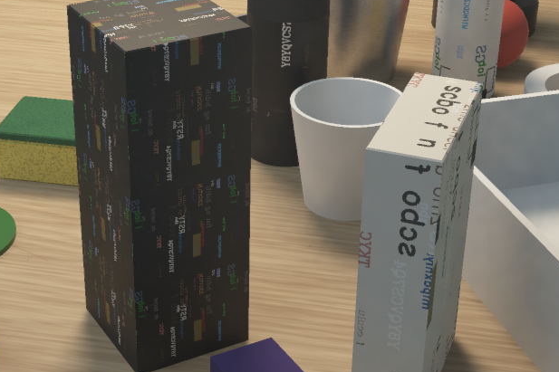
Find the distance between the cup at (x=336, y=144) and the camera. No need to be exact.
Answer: 79 cm
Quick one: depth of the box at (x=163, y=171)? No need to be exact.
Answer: 62 cm
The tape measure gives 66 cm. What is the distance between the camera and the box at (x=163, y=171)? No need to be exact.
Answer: 66 cm
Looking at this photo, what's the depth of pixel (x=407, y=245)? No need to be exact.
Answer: 62 cm
